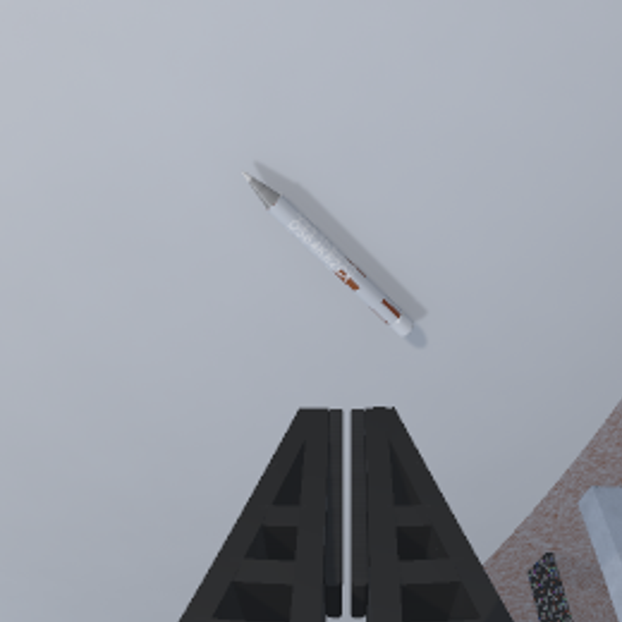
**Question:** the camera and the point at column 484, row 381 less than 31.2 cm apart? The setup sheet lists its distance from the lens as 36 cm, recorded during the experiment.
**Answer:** No

